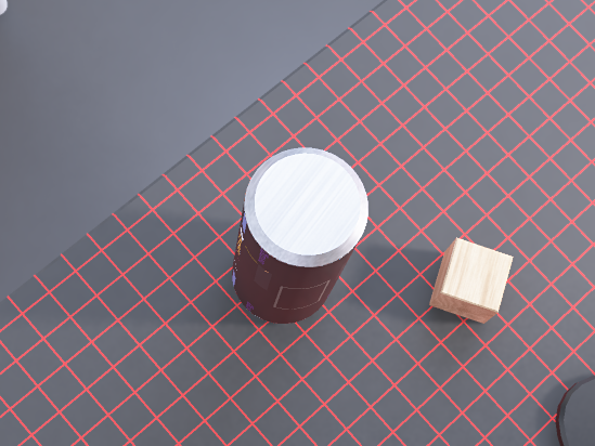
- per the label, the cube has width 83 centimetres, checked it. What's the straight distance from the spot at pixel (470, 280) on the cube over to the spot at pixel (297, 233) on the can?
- 14.3 centimetres
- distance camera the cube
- 61.5 centimetres
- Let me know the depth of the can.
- 50.4 centimetres
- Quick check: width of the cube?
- I think there's been a mix-up: it looks like 3.4 centimetres, not 83 centimetres.
